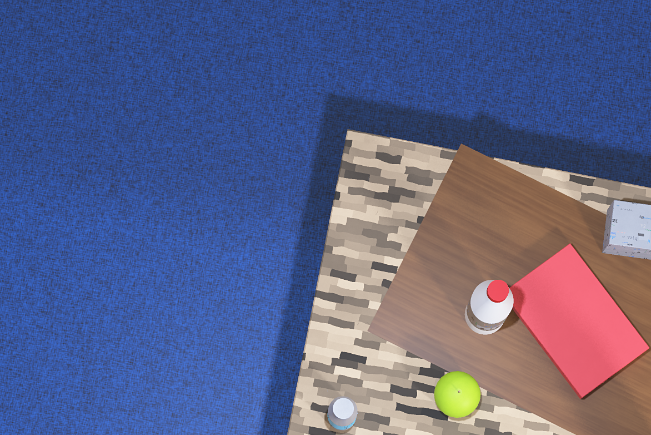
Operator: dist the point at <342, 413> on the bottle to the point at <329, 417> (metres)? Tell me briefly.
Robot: About 0.04m, straight-line.
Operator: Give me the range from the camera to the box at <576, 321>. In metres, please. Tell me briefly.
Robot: I'd estimate 3.59m.
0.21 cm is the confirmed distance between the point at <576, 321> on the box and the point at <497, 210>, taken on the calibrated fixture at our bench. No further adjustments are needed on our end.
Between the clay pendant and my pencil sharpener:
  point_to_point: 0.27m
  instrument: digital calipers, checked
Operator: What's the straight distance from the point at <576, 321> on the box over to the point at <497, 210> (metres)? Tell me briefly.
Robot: That 0.21 cm doesn't fit this picture. I'd estimate 0.21m.
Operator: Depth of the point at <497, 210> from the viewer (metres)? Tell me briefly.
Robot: I'd estimate 3.64m.
